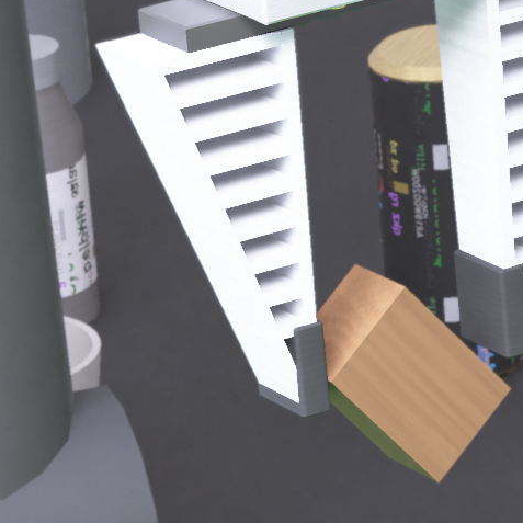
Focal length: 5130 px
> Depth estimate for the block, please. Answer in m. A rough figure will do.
Approximately 1.14 meters
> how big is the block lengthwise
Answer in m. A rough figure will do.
Approximately 0.04 meters
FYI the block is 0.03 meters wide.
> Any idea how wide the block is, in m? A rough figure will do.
0.03 meters
